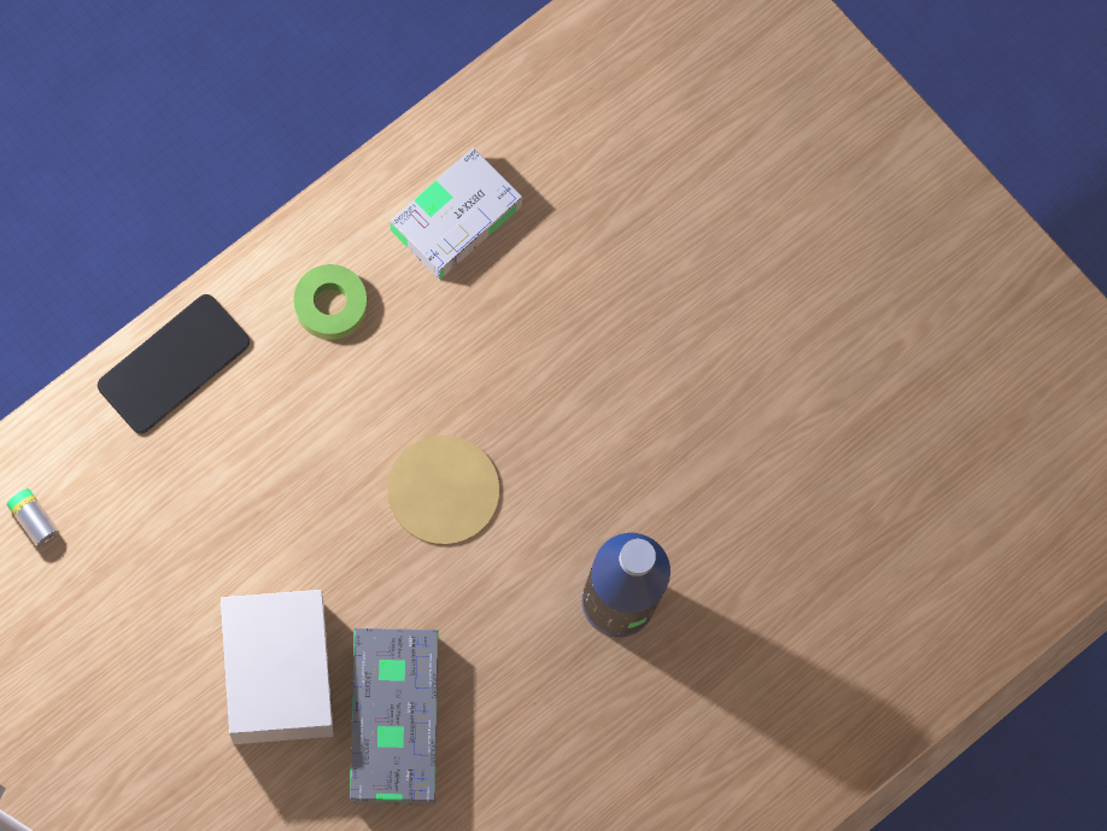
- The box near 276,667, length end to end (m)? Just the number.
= 0.13
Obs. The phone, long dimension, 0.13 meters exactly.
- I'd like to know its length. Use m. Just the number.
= 0.13
